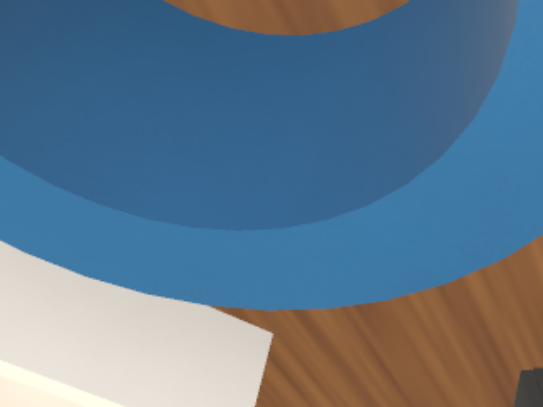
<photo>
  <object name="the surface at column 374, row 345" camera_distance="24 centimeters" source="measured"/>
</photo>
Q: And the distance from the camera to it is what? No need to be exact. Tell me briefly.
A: Using the given value, 24 centimeters.
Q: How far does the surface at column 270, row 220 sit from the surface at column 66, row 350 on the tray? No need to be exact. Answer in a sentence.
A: It comes to 11 centimeters.
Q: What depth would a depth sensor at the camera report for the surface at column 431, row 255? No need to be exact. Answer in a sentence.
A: The camera is 12 centimeters from the surface at column 431, row 255.
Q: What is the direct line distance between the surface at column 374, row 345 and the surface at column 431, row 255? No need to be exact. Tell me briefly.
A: Straight line: 12 centimeters.
